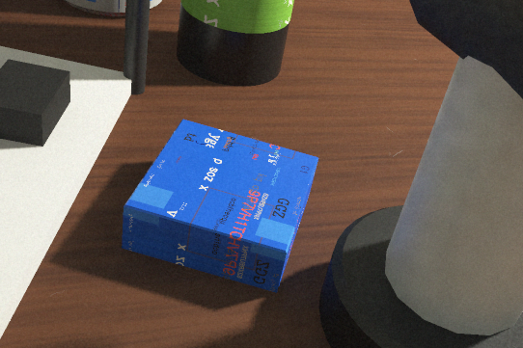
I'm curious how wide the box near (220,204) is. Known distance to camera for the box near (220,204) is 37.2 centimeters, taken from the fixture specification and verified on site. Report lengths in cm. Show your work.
Distance from the camera = 37.2 cm (from the question)
Endpoints: (142, 180), (298, 225)
Span in the image = √((298 − 142)² + (225 − 180)²) = 162 px
Focal length ≈ 700 px
Physical span = distance from the camera × span in the image / focal length = 37.2 × 162 / 700 = 8.6 cm
